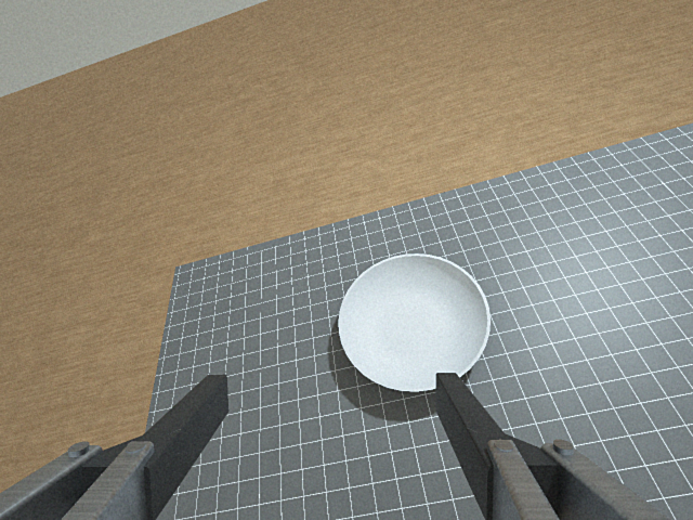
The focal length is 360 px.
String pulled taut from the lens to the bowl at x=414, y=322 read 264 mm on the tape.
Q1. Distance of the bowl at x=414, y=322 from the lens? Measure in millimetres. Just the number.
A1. 264

